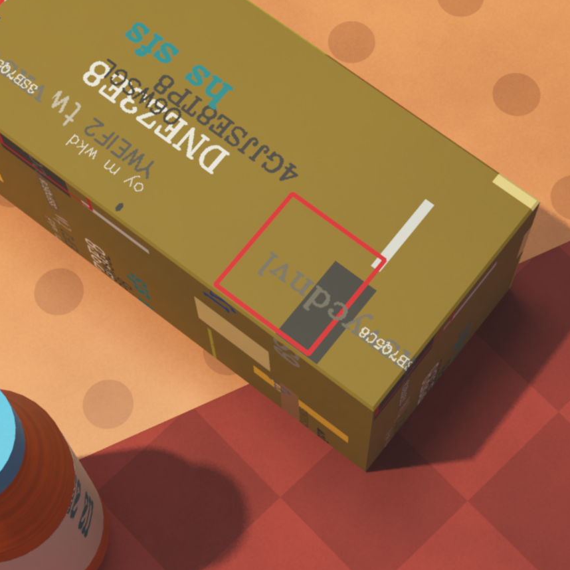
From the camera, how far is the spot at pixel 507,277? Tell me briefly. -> 0.482 meters from the camera.
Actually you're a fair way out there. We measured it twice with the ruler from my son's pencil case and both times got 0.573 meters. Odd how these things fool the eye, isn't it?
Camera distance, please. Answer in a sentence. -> It's 0.573 meters away.
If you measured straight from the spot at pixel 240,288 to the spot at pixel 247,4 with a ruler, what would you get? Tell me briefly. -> 0.105 meters
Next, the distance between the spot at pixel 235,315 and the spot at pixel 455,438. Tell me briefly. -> 0.112 meters
